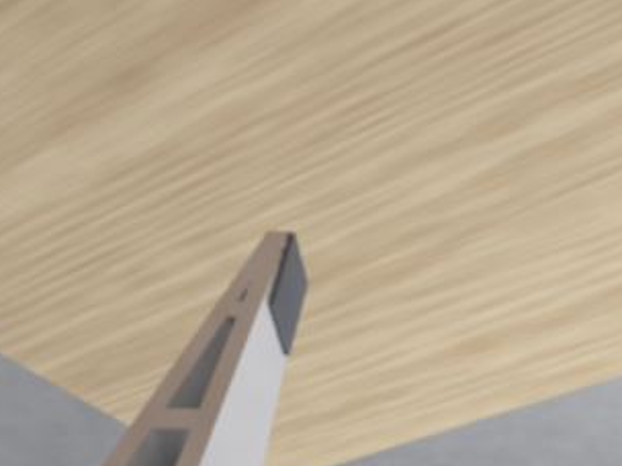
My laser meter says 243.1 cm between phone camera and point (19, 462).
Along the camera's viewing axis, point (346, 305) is 51.5 cm out.
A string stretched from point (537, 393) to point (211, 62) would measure 32.1 cm.
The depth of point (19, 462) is 243.1 cm.
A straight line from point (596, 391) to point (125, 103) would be 167.5 cm long.
